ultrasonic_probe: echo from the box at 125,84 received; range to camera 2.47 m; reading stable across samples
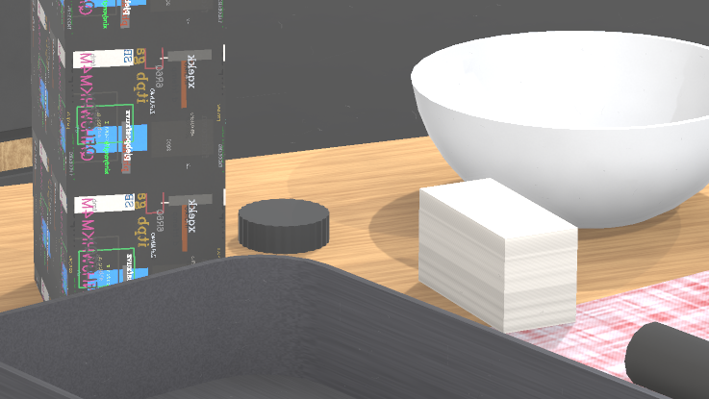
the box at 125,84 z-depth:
2.47 m.
